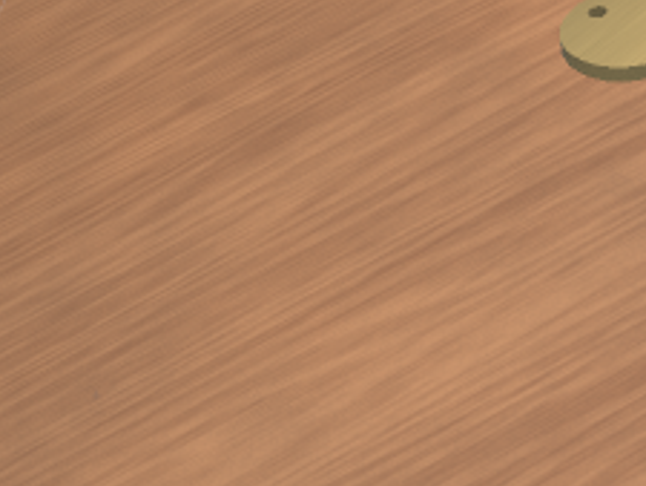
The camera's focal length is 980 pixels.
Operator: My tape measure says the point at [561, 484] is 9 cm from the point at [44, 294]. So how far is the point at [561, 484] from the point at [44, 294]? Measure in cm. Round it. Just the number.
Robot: 9
